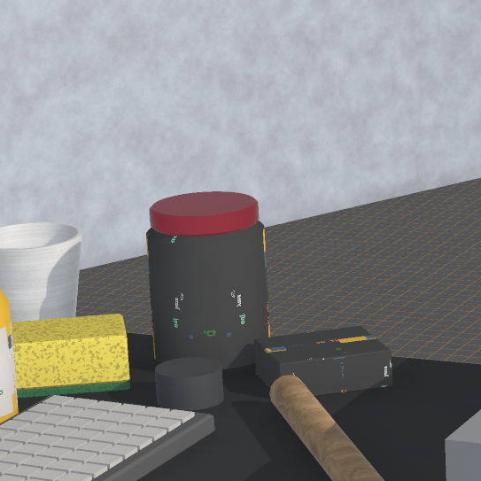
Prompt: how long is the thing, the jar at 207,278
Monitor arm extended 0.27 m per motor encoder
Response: about 0.12 m

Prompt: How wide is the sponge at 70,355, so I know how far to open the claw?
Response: about 0.08 m

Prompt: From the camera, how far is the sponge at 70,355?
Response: about 1.74 m

